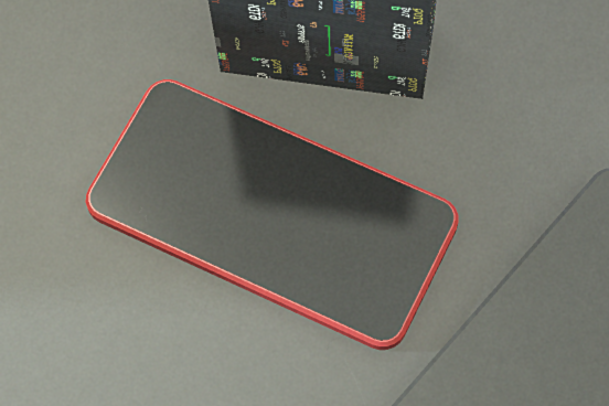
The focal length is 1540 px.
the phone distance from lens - 65 cm
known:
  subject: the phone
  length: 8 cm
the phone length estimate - 8 cm
